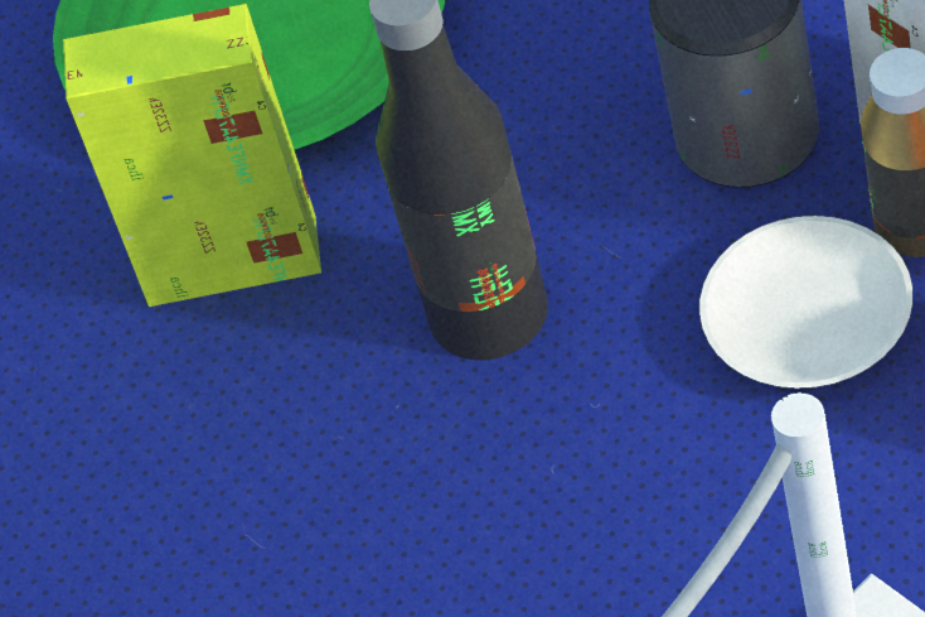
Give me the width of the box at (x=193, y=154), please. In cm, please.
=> 9
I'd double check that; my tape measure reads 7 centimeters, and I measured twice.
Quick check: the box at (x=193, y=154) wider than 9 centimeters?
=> Nope.
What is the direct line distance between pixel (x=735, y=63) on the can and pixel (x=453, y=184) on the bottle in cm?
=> 12
